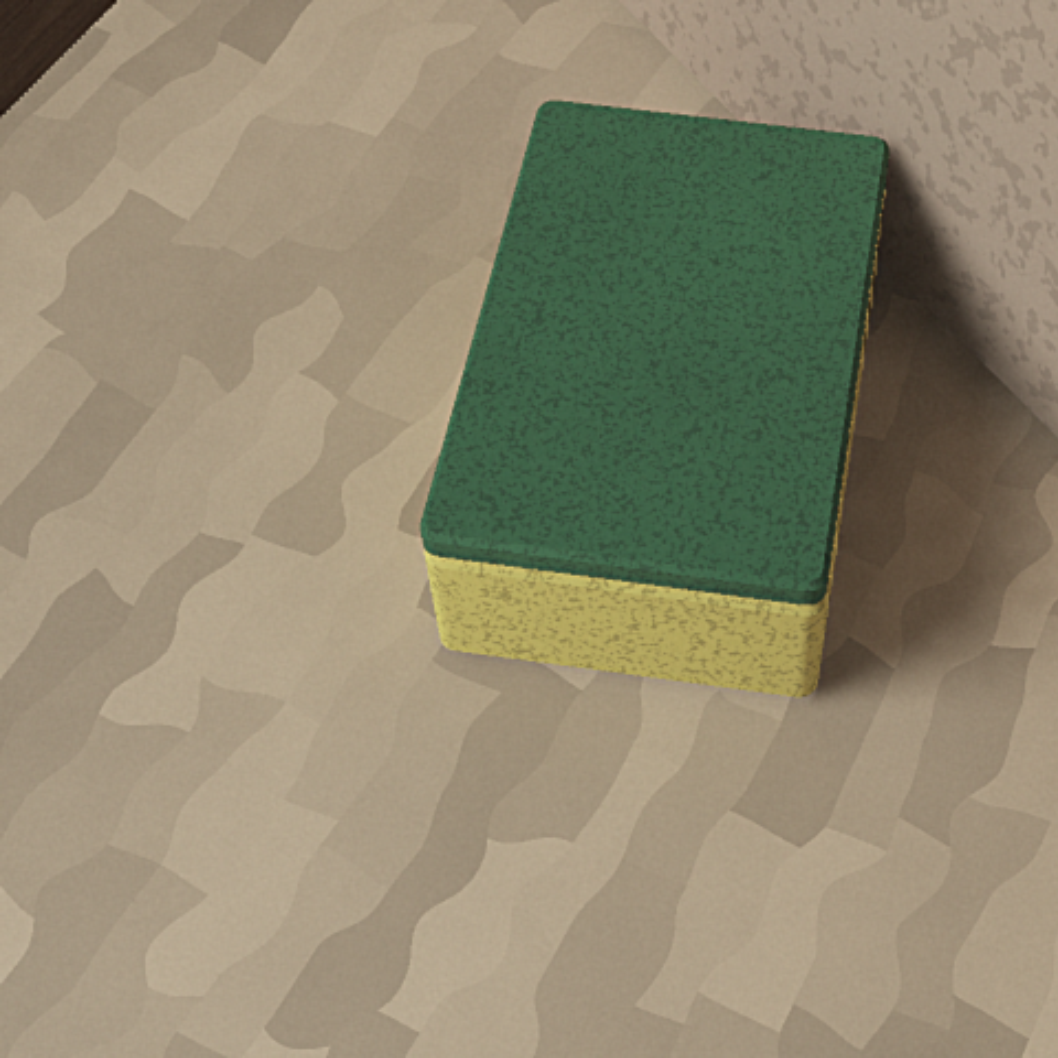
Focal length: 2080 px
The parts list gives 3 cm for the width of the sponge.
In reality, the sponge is 3 cm wide.
